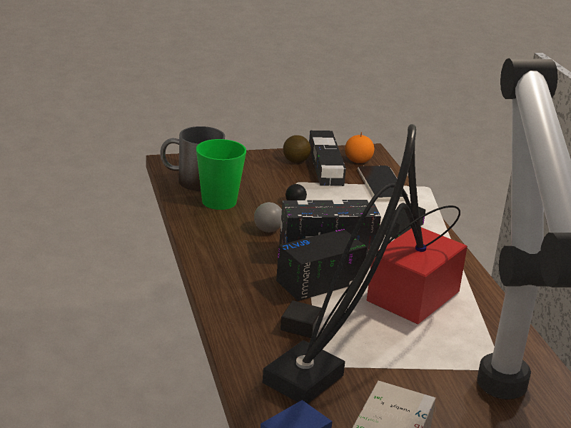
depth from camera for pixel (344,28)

5.56 m

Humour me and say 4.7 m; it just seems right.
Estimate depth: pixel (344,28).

5.56 m

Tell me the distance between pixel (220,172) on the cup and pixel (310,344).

0.5 m

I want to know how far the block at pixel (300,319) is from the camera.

1.45 m

